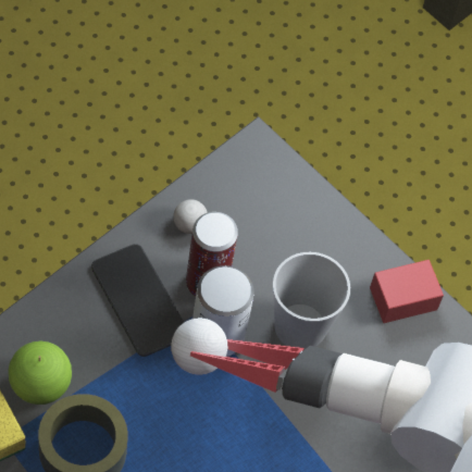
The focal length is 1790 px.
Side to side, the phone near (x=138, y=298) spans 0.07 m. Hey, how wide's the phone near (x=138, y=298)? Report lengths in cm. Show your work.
Real size = 7.0 cm (from the question)
So the width is 7.0 cm.
